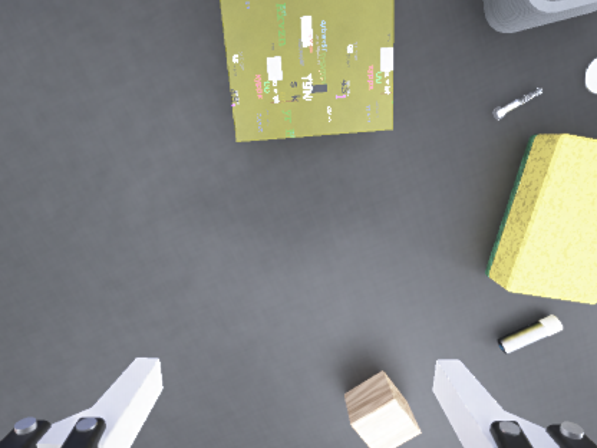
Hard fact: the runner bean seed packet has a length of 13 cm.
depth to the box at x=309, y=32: 24.9 cm
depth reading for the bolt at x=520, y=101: 29.9 cm
